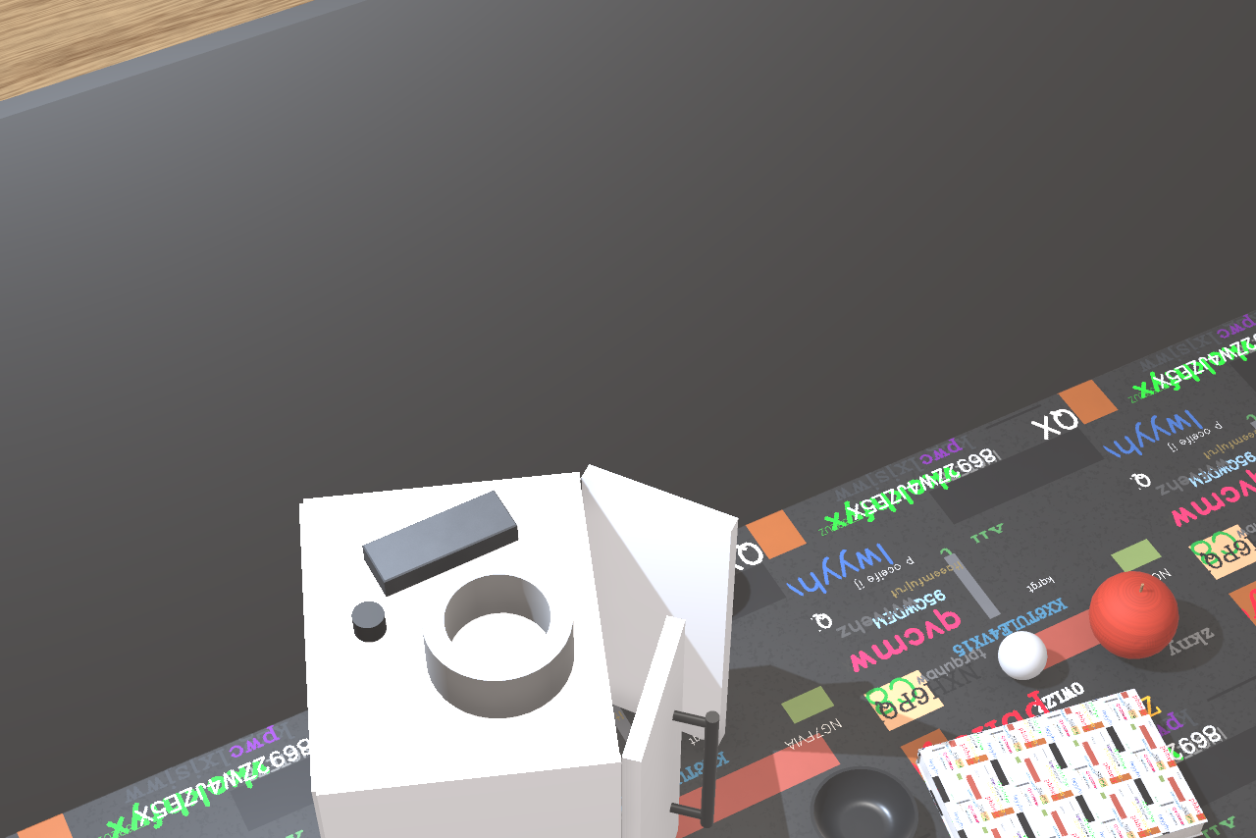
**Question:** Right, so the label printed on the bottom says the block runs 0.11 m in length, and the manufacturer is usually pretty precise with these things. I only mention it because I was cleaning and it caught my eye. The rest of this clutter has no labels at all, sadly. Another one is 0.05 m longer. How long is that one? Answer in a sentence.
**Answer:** That would be 0.16 m.

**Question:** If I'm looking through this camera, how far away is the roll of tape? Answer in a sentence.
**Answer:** It's 1.62 m away.

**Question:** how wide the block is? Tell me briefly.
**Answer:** 0.04 m wide.

